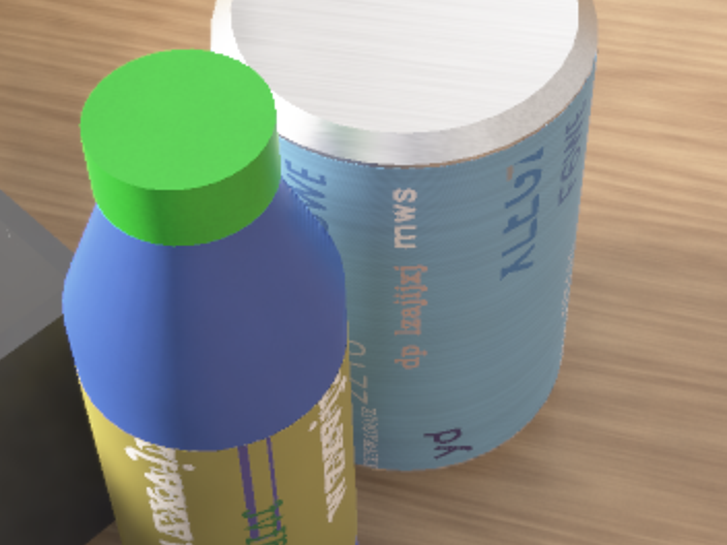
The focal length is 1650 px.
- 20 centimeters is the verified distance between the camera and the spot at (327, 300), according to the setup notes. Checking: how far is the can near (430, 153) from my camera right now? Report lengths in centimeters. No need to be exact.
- It's 21 centimeters away.
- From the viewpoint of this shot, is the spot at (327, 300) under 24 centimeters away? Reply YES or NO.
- YES.
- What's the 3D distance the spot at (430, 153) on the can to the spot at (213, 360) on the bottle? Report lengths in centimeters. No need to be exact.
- I get 4 centimeters.
